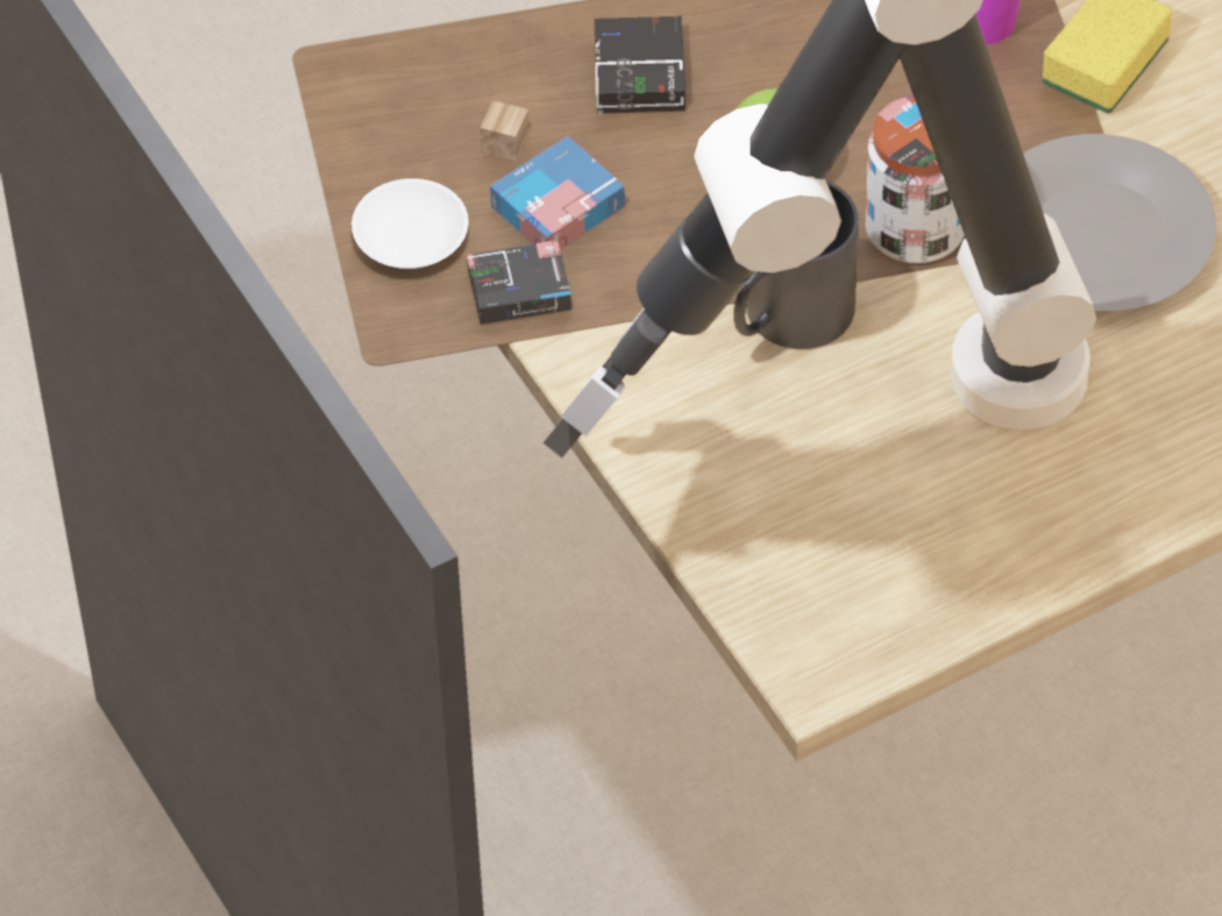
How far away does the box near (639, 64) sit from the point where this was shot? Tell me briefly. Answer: Estimated at 3.99 m.
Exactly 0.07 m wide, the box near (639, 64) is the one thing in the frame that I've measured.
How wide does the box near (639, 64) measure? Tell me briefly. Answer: 0.07 m, going by the figure you gave.
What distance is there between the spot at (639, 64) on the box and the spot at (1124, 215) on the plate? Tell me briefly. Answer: 0.41 m
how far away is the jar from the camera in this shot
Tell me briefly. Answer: That's 3.7 m.
